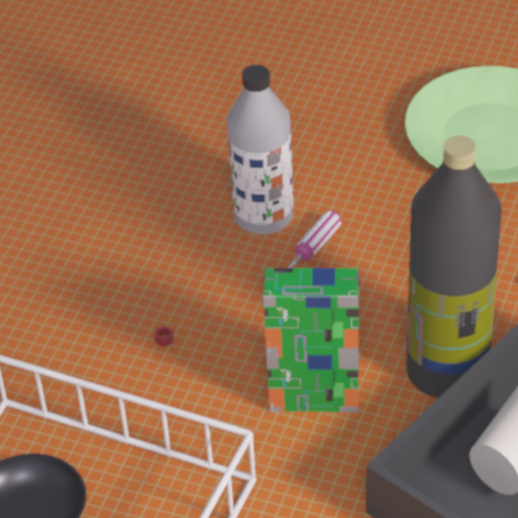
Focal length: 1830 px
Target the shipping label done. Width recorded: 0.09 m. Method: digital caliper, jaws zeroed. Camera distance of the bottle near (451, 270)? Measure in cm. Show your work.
Actual size ≈ 8.6 cm
Edges: (409, 265), (496, 268)
Size in pixels = sqrt((496 - 409)^2 + (268 - 265)^2) = 87 px
Distance = focal length * actual size / size in pixels = 1830 * 8.6 / 87 = 180.9 cm
